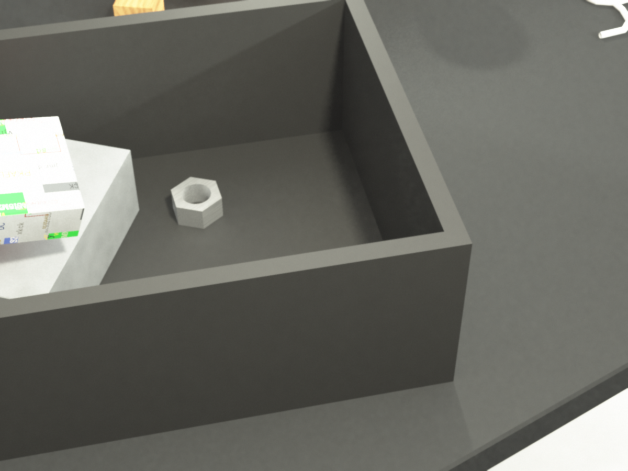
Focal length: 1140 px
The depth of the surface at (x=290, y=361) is 65 cm.
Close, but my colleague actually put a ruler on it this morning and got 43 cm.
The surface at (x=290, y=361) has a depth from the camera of 43 cm.
